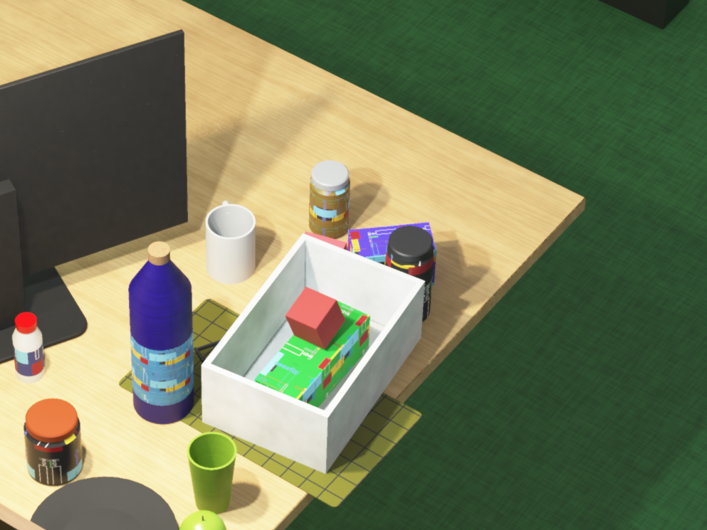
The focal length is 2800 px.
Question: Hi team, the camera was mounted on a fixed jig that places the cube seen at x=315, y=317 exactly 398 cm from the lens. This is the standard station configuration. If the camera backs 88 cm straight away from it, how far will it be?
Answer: 486 cm

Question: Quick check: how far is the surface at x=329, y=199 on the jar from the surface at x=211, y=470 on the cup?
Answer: 58 cm

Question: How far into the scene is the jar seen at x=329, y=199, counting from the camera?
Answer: 422 cm

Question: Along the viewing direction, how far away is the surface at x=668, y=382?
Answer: 511 cm

